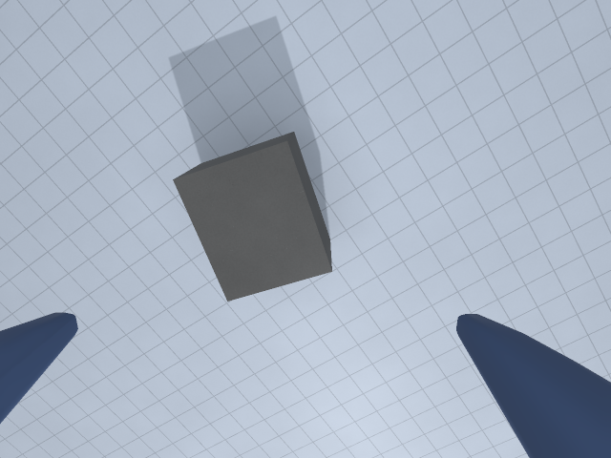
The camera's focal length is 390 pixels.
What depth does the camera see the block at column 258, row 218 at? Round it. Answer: 0.18 m
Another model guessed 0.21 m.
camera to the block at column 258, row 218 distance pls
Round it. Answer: 0.18 m
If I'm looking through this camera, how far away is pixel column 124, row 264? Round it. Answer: 0.24 m
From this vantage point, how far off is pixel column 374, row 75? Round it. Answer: 0.2 m
